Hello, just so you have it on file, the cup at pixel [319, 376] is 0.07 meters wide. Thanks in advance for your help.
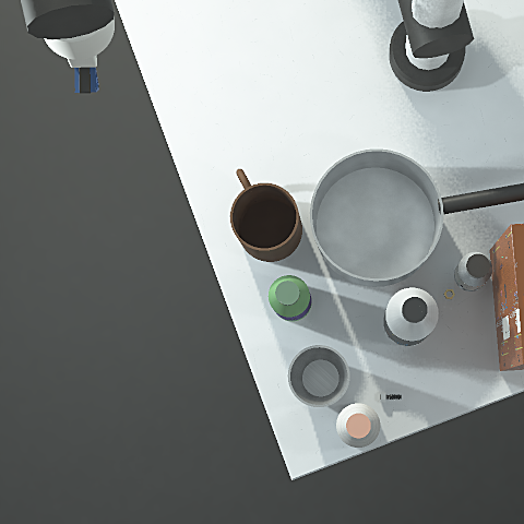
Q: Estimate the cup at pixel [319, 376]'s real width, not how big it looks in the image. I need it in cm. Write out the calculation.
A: Physical size: about 7.0 cm (as stated)
So the width is 7.0 cm.
